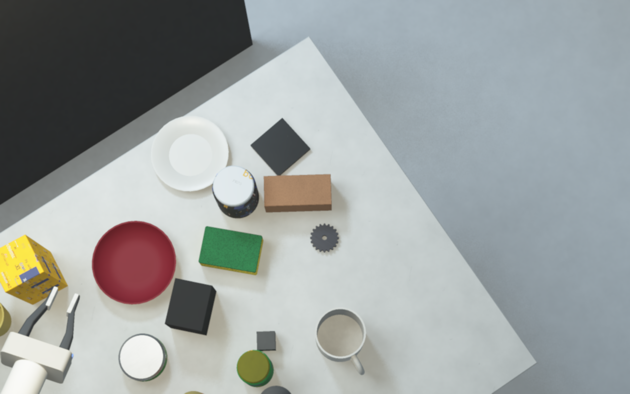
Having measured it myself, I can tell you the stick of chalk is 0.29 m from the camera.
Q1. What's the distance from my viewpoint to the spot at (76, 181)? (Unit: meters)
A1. 3.04

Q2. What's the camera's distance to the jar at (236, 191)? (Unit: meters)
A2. 2.08

